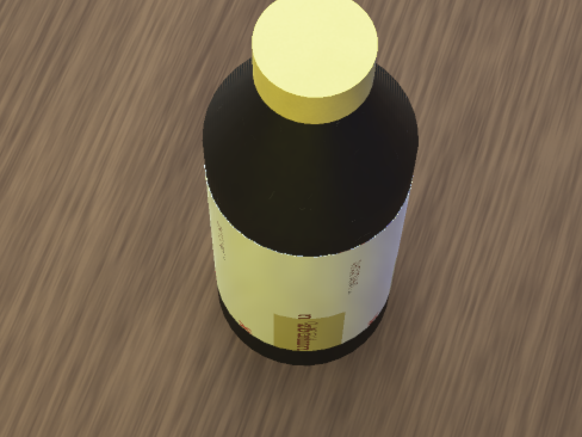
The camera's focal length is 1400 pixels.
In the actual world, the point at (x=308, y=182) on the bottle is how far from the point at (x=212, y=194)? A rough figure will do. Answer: That's roughly 4 cm.
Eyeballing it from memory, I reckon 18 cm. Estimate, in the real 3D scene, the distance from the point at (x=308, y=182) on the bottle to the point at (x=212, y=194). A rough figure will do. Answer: It's about 4 cm.
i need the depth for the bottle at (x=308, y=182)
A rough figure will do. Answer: The camera is 35 cm from the bottle at (x=308, y=182).
